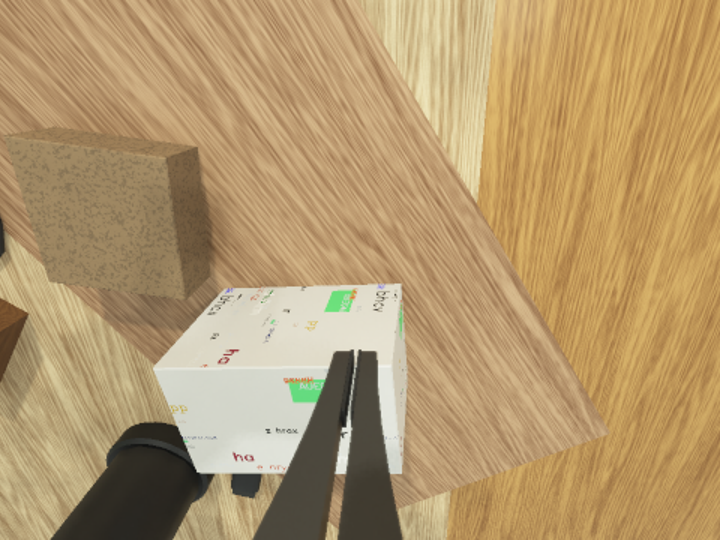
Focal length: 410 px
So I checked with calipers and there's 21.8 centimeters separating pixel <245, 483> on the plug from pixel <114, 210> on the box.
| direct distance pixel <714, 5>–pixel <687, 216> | 36.2 centimeters |
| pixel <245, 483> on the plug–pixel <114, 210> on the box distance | 21.8 centimeters |
